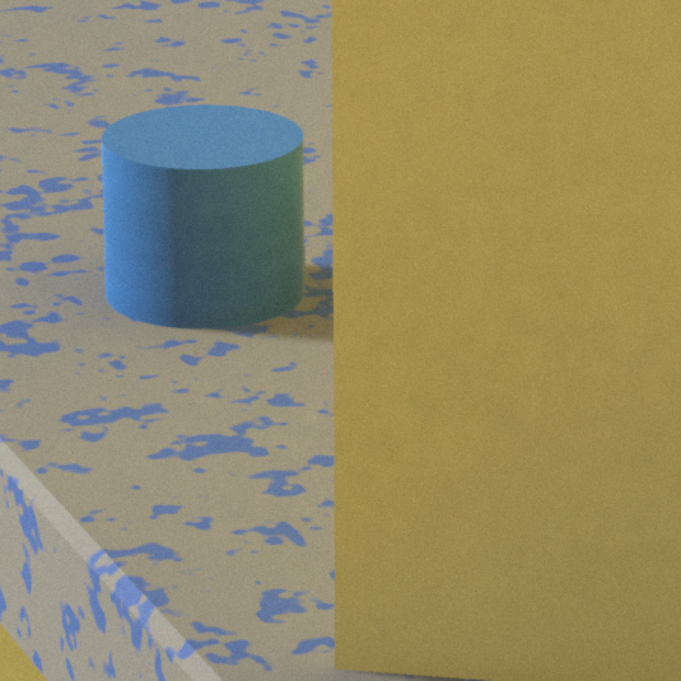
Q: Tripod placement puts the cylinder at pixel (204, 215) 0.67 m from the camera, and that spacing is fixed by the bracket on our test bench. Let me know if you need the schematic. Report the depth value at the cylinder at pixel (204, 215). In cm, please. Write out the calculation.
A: Distance ~ 67.0 cm (given)
Answer: 67.0 cm
